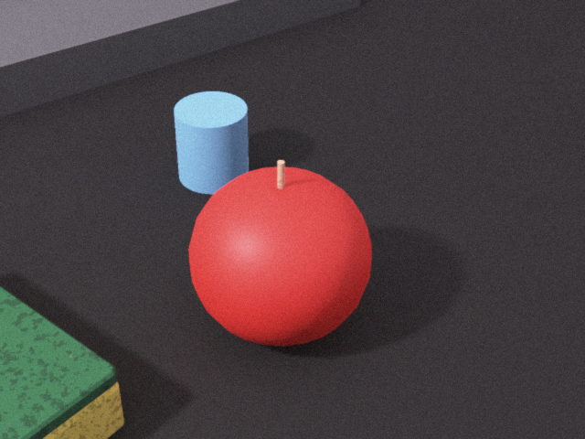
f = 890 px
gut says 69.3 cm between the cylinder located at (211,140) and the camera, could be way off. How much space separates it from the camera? roughly 39 cm
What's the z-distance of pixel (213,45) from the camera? roughly 52.1 cm
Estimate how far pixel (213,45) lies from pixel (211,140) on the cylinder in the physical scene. roughly 14.8 cm
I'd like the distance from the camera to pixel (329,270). roughly 29.6 cm
